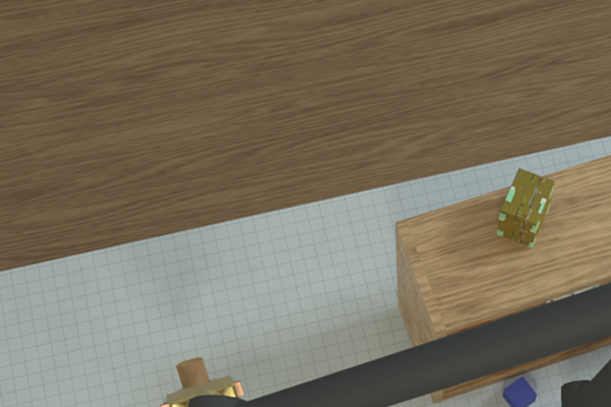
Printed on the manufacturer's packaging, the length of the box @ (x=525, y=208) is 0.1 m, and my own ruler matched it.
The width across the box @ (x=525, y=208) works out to 0.06 m.
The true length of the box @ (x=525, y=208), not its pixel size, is 0.1 m.
